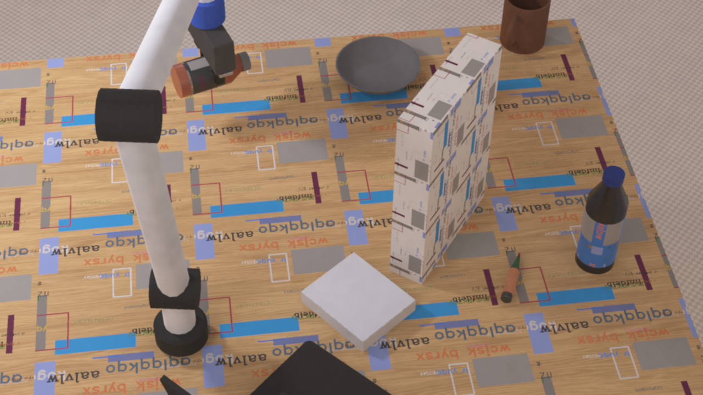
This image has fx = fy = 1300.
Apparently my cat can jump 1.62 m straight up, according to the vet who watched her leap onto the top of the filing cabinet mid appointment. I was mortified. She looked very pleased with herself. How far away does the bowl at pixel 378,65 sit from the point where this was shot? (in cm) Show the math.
True size ≈ 14.2 cm
Opposite edges: (335, 65), (420, 65)
Size in the image = 420 - 335 = 85 px
Distance = focal length · true size / size in the image = 1300 · 14.2 / 85 = 217.2 cm
